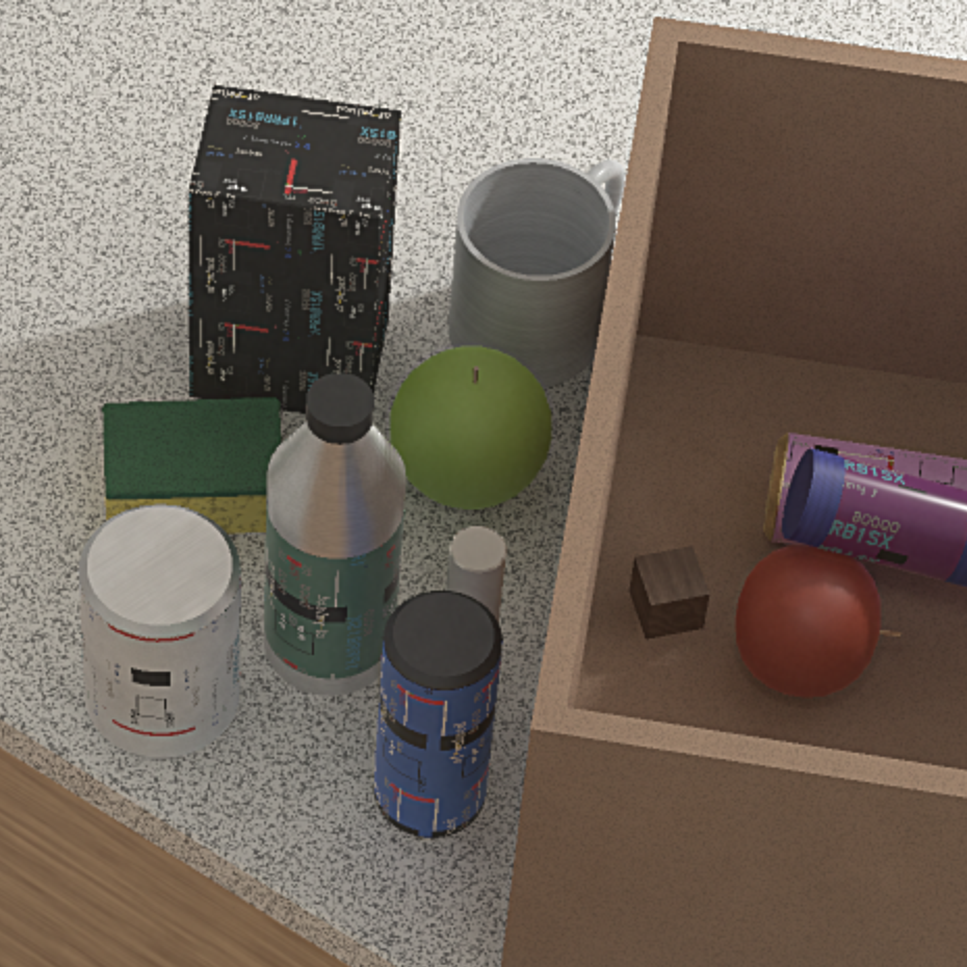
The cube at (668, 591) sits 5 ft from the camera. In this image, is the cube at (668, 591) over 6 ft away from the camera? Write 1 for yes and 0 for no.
0

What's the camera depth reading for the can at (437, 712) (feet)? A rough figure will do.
The distance between the lens and the can at (437, 712) is 5 ft.

